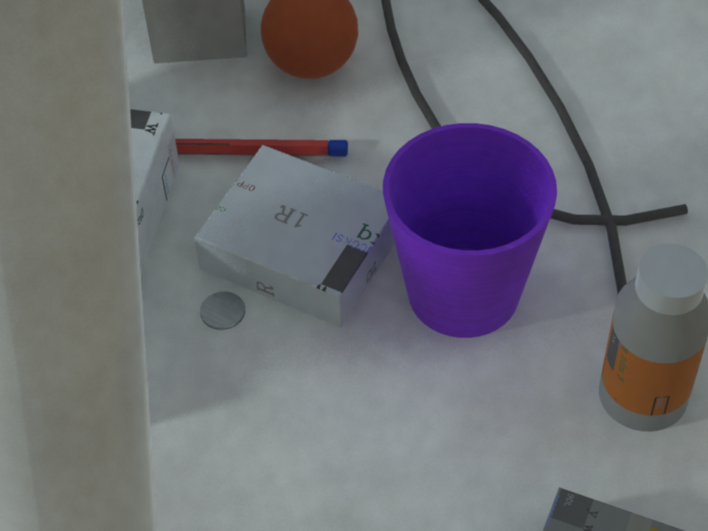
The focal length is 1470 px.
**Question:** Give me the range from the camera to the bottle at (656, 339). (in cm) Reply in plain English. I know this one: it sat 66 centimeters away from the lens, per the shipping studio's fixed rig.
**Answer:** Using the given value, 66 centimeters.

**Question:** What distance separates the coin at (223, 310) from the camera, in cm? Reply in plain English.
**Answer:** That's 76.5 centimeters.

